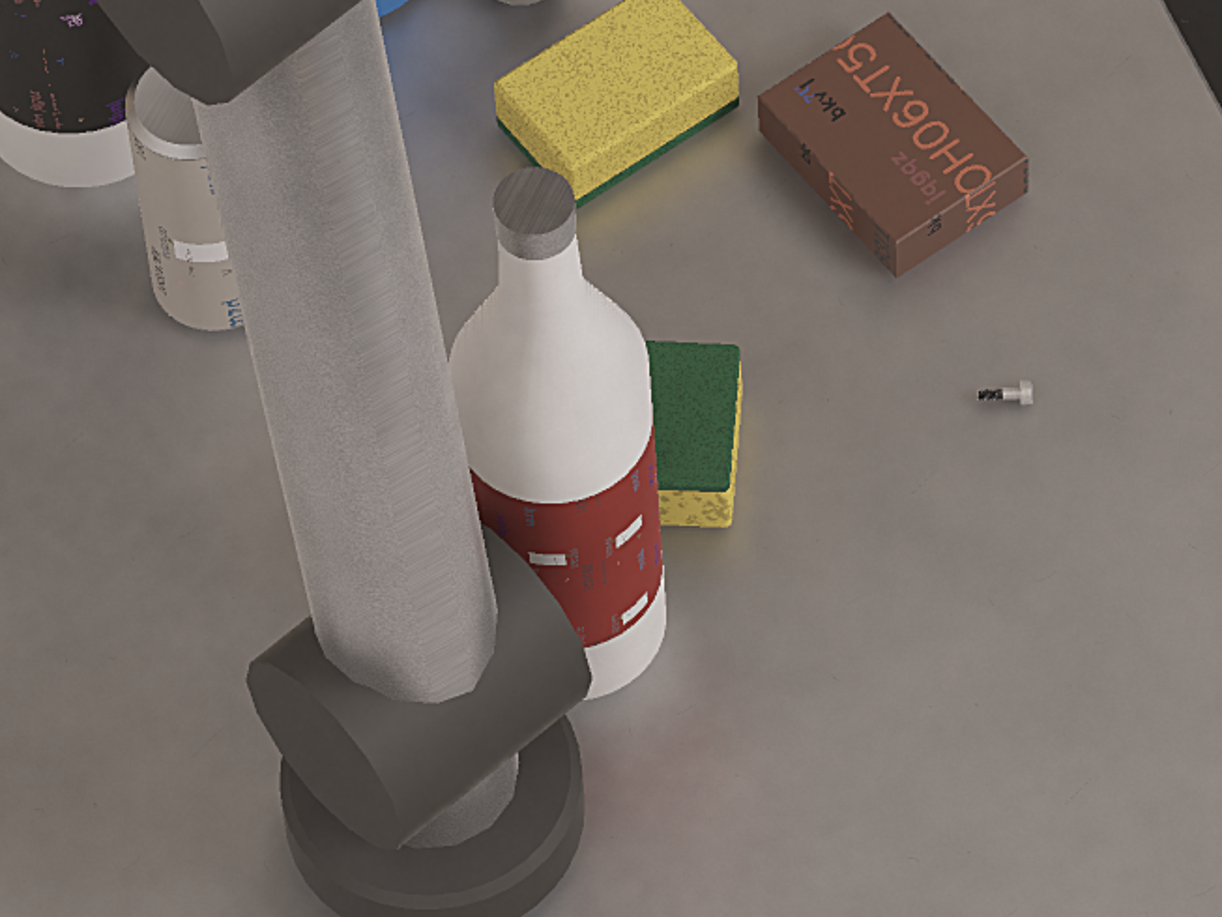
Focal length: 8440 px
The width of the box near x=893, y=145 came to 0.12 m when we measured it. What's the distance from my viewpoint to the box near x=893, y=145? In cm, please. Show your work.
Actual size = 12.0 cm (from the question)
Opposite edges: (815, 61), (971, 228)
Size in pixels = sqrt((971 - 815)^2 + (228 - 61)^2) = 229 px
Distance = focal length * actual size / size in pixels = 8440 * 12.0 / 229 = 442.3 cm
